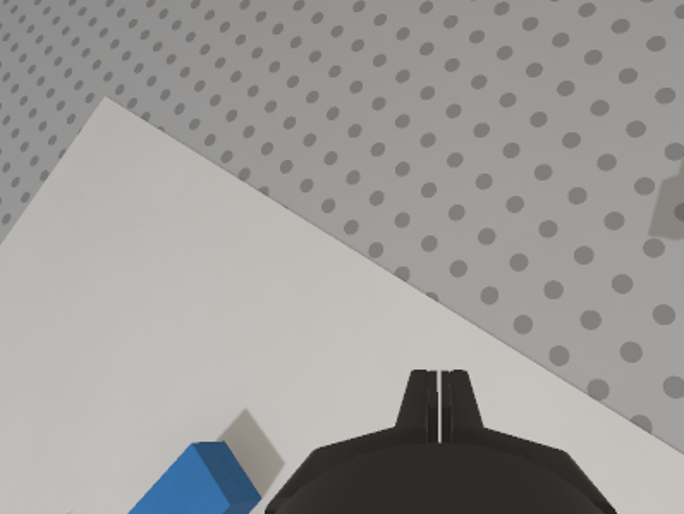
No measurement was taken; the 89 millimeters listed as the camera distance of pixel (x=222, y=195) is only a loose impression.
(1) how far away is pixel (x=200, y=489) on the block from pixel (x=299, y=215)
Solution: around 149 millimeters
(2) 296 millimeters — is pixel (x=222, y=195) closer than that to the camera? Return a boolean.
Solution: false
